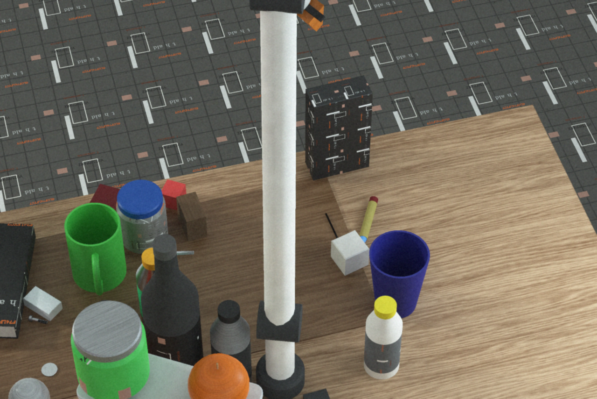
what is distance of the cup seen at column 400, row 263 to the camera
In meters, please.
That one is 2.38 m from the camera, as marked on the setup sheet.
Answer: 2.38
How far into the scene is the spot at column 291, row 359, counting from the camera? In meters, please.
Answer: 2.25
